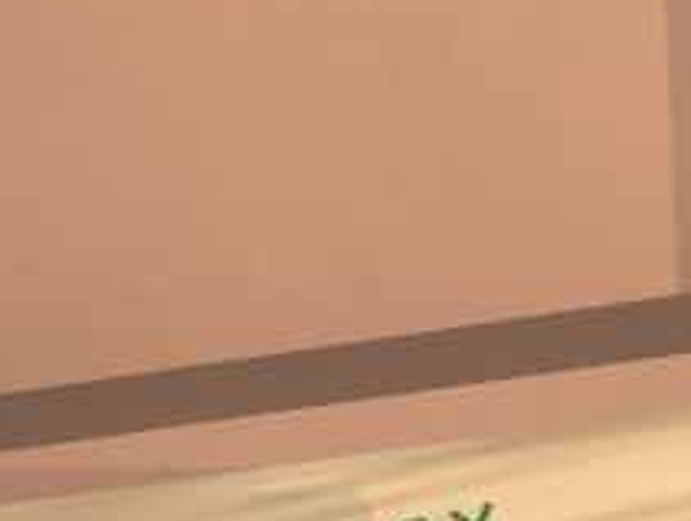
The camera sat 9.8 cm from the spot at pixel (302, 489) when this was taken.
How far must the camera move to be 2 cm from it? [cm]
7.8 cm
